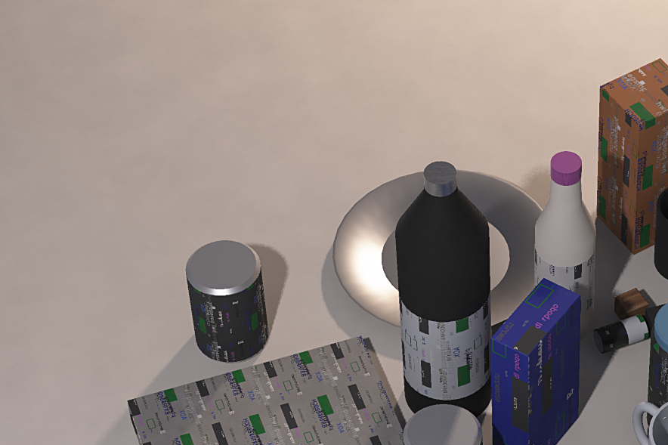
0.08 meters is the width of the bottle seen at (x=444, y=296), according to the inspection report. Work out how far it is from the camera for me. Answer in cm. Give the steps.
Physical span = 8.0 cm, as given
Opposite edges: (398, 290), (490, 288)
Span in pixels = √((490 − 398)² + (290 − 288)²) = 92 px
Focal length ≈ 2570 px
Depth = focal length × physical span / span in pixels = 2570 × 8.0 / 92 = 223.5 cm
